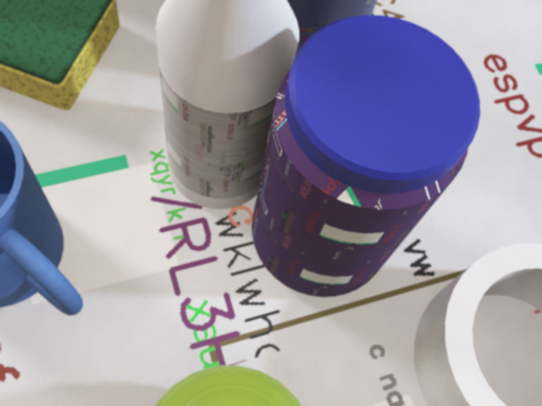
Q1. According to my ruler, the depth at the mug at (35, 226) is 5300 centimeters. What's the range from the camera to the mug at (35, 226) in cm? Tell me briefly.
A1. I think there's been a mix-up: it looks like 29.2 centimeters, not 5300 centimeters.

